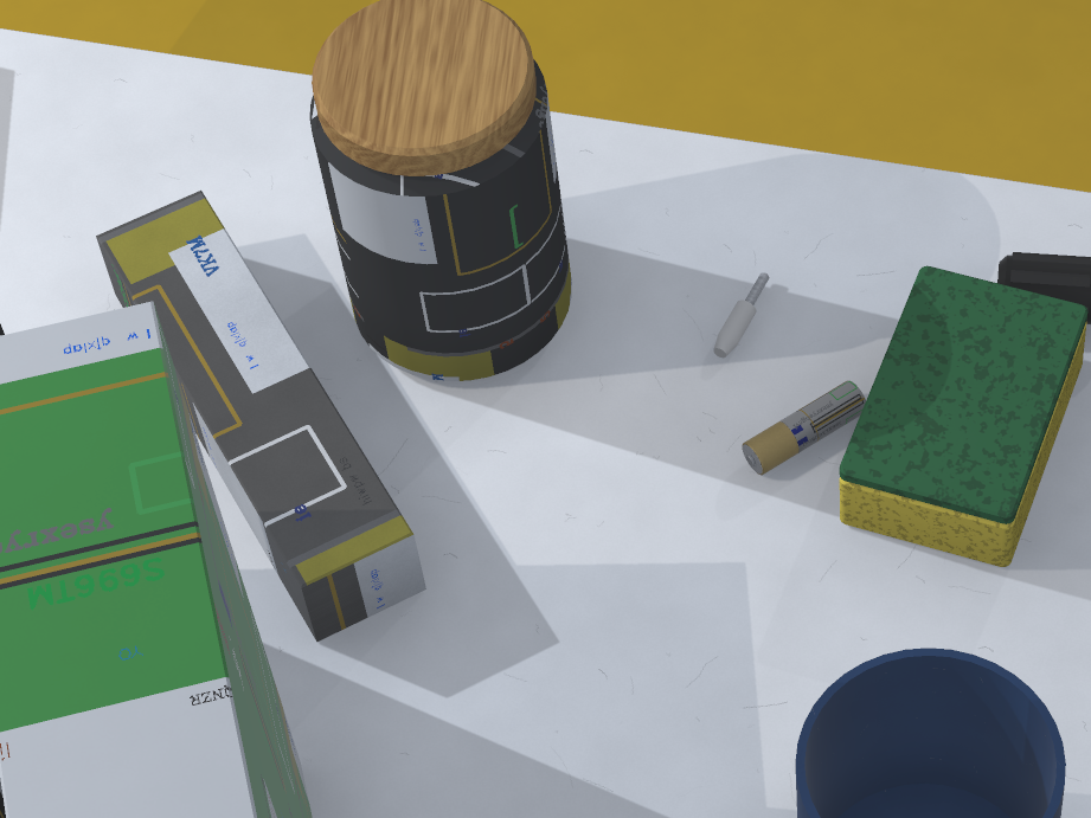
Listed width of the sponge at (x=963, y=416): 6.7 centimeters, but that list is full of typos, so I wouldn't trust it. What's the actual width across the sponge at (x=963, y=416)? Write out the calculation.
Depth: about 110.5 cm
Endpoints: (875, 382), (1052, 446)
Apparent size = sqrt((1052 - 875)^2 + (446 - 382)^2) = 188 px
Focal length: about 2950 px
True size = depth * apparent size / focal length = 110.5 * 188 / 2950 = 7.0 cm
